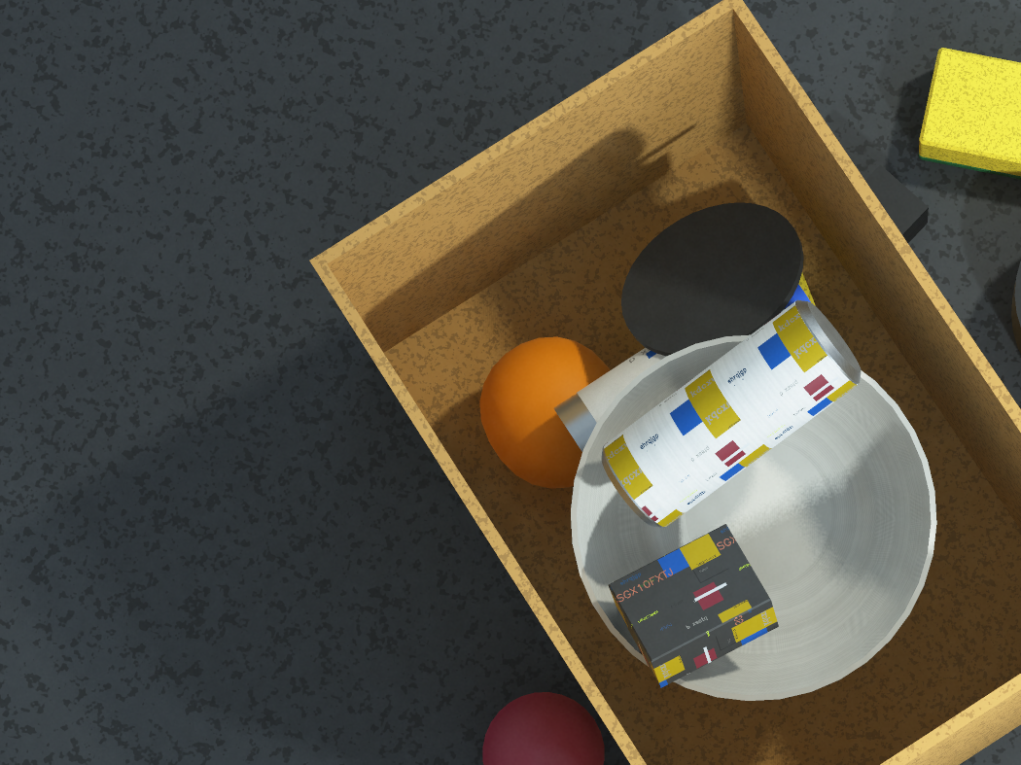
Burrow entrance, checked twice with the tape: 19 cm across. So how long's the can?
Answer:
14 cm.
